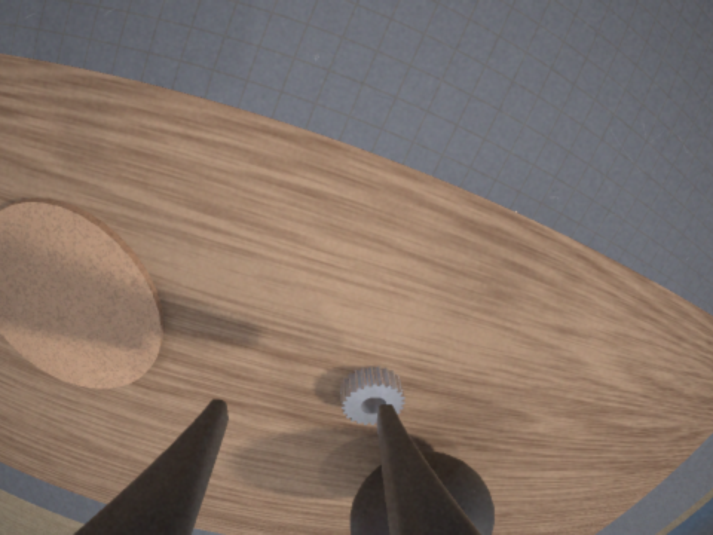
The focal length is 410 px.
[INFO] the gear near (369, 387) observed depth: 0.156 metres
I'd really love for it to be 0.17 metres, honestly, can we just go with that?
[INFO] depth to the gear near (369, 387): 0.156 metres
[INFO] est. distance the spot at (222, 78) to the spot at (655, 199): 0.166 metres
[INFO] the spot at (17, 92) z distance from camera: 0.094 metres
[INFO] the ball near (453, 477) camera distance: 0.162 metres
